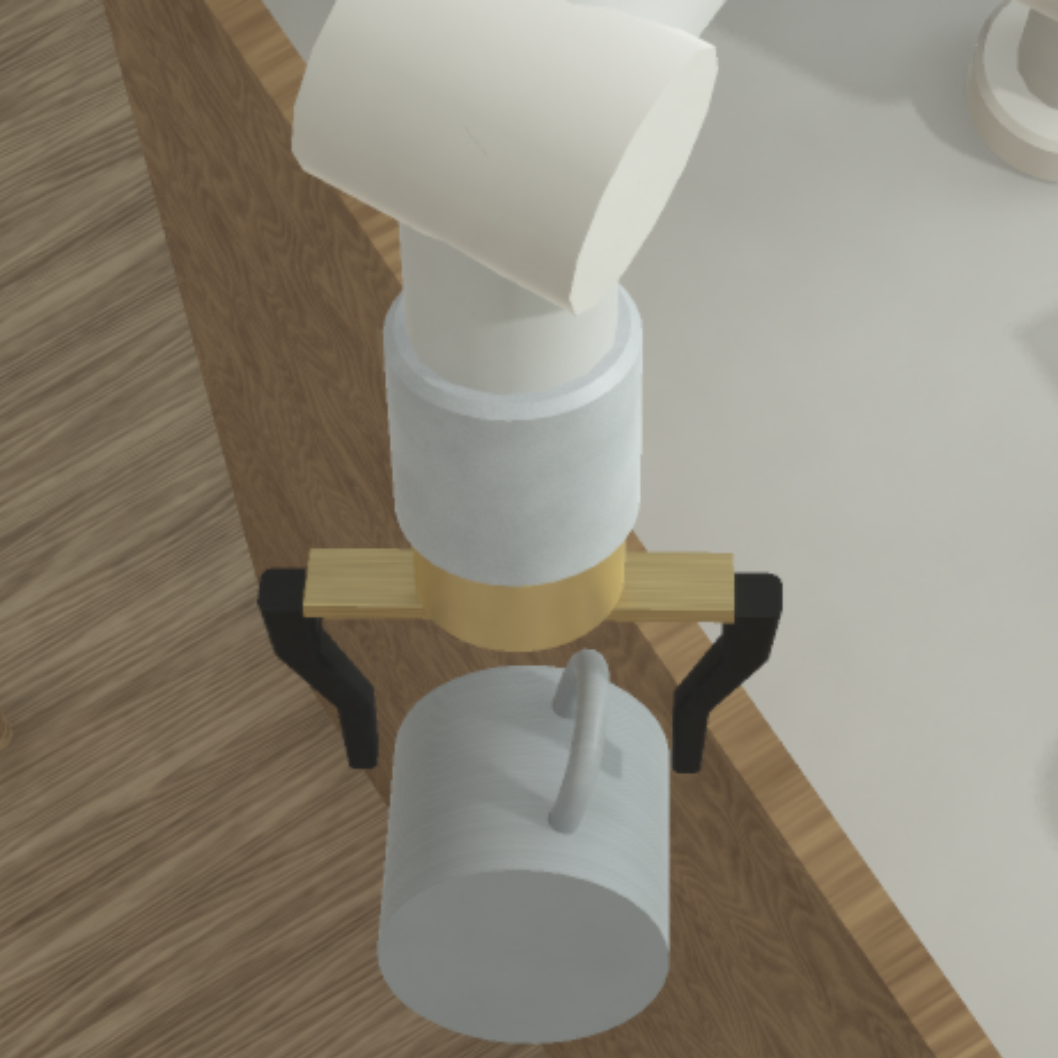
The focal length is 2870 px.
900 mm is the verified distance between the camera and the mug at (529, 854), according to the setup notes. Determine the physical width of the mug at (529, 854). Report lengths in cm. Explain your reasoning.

Depth = 90.0 cm (your figure)
Opposite edges: (386, 846), (668, 846)
Apparent size = 668 − 386 = 282 px
Real size = depth × apparent size / focal length = 90.0 × 282 / 2870 = 8.8 cm
